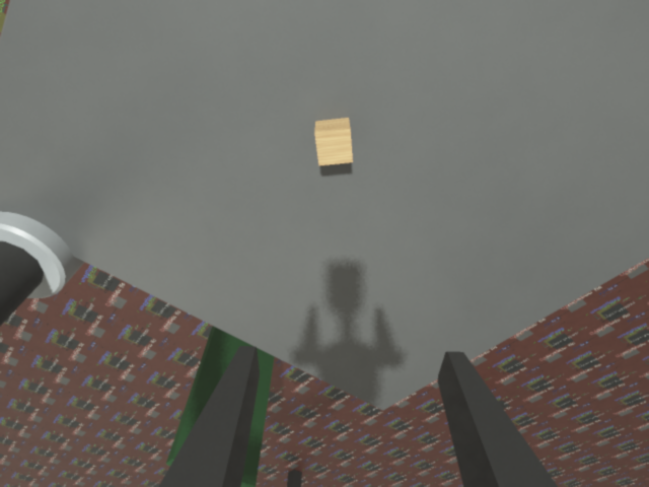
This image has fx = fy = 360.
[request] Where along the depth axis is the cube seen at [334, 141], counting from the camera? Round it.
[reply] 26cm
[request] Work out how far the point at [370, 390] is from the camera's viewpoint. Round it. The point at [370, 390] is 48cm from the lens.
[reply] 48cm
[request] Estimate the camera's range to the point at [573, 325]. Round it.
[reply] 175cm
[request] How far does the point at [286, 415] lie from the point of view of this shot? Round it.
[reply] 225cm
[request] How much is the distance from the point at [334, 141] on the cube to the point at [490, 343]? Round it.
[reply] 31cm
